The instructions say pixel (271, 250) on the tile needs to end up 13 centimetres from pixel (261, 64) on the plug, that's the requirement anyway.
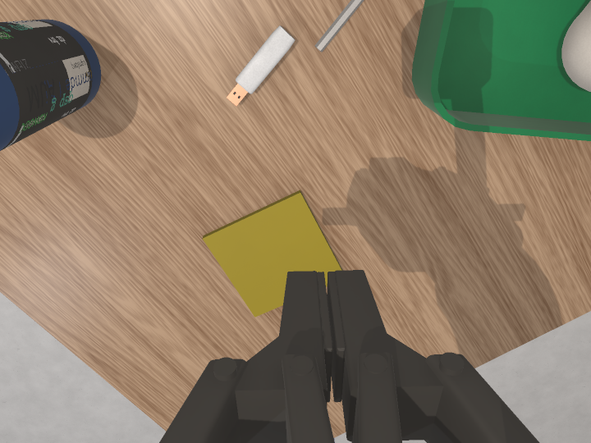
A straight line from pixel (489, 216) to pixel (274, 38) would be 19.8 centimetres long.
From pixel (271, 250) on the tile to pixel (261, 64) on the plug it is 13.1 centimetres.
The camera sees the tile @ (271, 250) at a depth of 33.6 centimetres.
